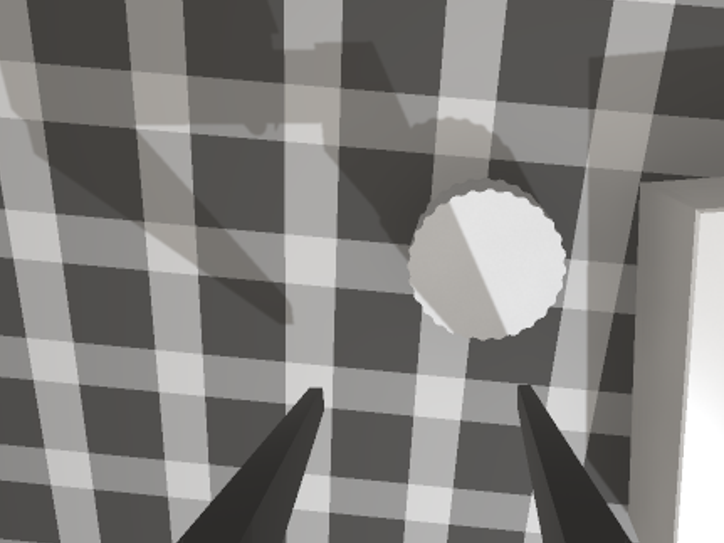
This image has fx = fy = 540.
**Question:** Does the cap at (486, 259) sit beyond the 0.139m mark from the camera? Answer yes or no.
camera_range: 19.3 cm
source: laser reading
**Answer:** Yes

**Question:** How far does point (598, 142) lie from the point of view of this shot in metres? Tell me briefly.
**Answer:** Depth: 0.2m.

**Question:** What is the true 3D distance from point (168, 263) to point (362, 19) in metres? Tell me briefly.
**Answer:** I get 0.129m.

